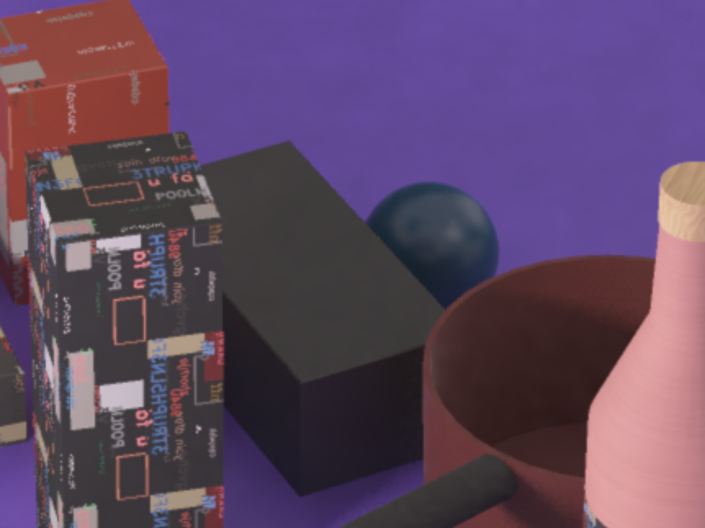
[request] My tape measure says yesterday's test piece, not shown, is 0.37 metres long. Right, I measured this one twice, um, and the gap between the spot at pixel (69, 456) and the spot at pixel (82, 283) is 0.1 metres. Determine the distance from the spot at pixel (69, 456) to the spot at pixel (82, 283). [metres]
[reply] 0.1 metres.
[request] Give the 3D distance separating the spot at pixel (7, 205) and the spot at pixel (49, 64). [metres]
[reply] 0.08 metres.
